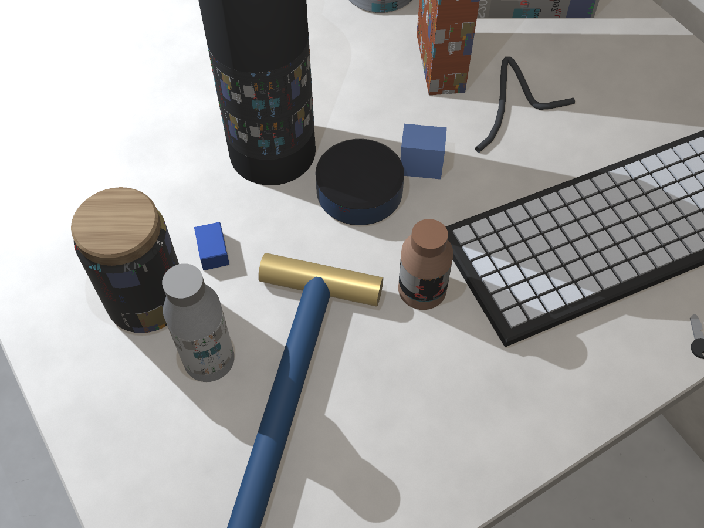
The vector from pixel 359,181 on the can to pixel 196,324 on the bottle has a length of 23.3 cm.
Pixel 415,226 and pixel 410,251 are 2.2 cm apart.
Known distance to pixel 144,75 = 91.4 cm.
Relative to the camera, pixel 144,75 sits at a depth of 91.4 cm.
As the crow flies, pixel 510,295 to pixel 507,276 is 2 cm.
